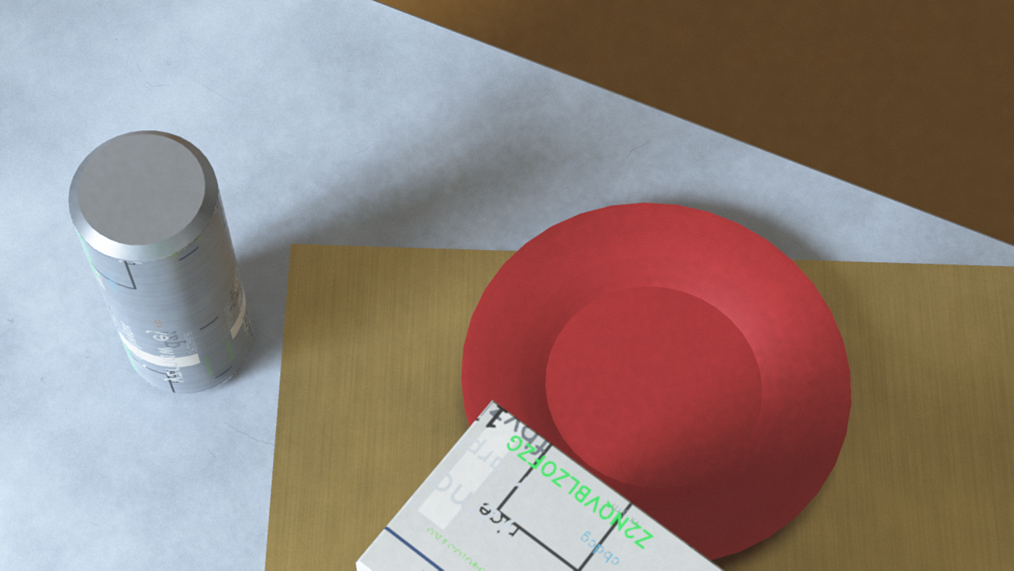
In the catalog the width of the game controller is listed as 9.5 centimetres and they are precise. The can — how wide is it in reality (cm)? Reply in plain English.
In reality, the can is 5.1 centimetres wide.

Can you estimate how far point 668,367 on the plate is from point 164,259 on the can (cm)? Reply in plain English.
As the crow flies, point 164,259 on the can to point 668,367 on the plate is 23 centimetres.

